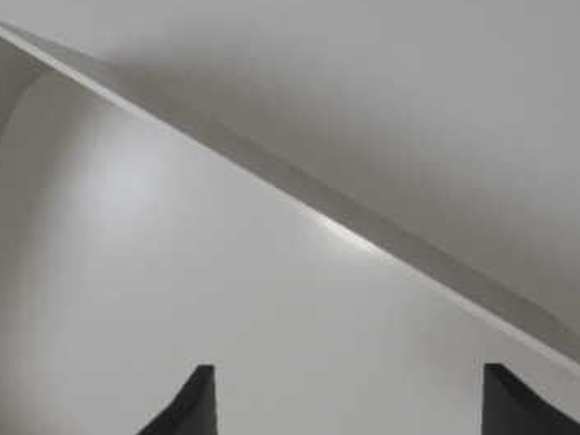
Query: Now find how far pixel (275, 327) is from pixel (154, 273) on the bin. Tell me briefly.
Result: The 3D distance between pixel (154, 273) on the bin and pixel (275, 327) comes to 2.3 inches.
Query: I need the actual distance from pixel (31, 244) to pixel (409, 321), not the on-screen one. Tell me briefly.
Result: The direct distance between pixel (31, 244) and pixel (409, 321) works out to 6.9 inches.
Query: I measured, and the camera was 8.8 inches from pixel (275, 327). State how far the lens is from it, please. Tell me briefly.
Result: Seen from the camera, pixel (275, 327) lies at a depth of 8.8 inches.
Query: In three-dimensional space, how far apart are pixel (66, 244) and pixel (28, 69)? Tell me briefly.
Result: The Euclidean distance from pixel (66, 244) to pixel (28, 69) measures 3.3 inches.
